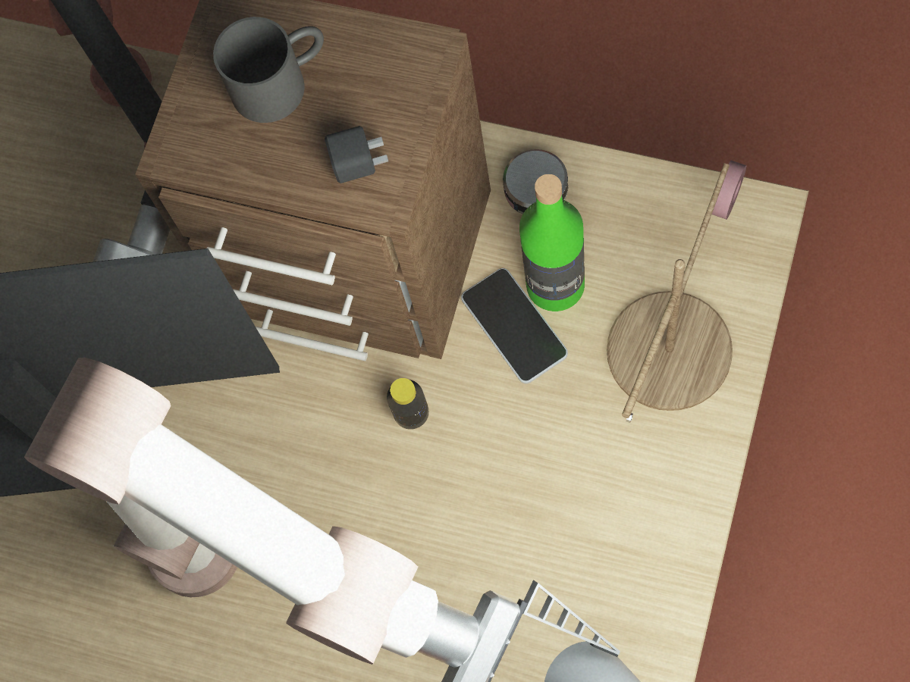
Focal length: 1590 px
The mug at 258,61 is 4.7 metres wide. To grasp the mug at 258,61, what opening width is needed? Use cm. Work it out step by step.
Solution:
4.7 metres can't be right, so I'll go by the picture.
Distance from the camera ≈ 168.1 cm
Endpoints: (213, 61), (302, 77)
Apparent size = sqrt((302 - 213)^2 + (77 - 61)^2) = 90 px
Physical size = distance from the camera * apparent size / focal length = 168.1 * 90 / 1590 = 9.5 cm
